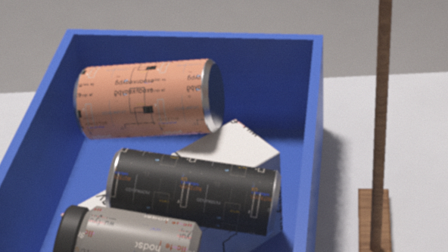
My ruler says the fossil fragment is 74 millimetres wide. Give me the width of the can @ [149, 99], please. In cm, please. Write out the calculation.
Depth ≈ 80.9 cm
Opposite edges: (146, 63), (151, 136)
Size in pixels = √((151 - 146)² + (136 - 63)²) = 73 px
Focal length ≈ 920 px
Physical size = depth · size in pixels / focal length = 80.9 · 73 / 920 = 6.4 cm
